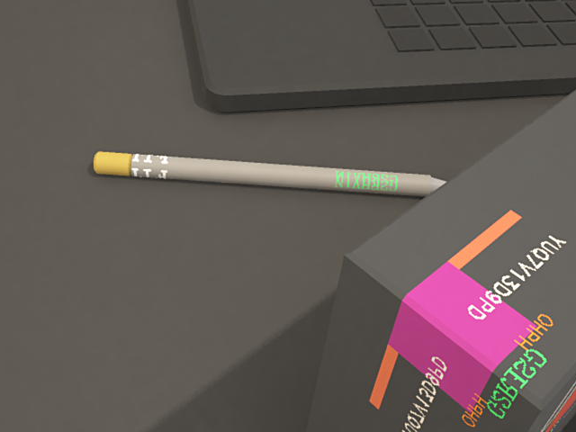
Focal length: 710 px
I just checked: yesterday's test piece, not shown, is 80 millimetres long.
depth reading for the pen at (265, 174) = 249 millimetres
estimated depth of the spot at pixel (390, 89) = 287 millimetres
